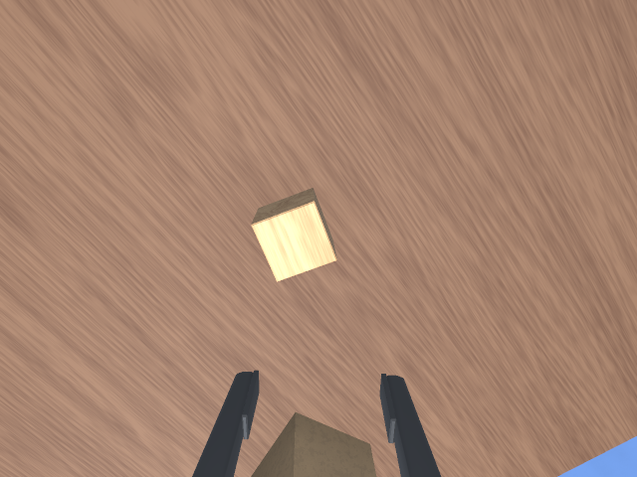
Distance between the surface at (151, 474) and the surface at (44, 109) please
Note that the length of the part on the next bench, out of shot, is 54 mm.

285 mm

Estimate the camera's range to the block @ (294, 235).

213 mm

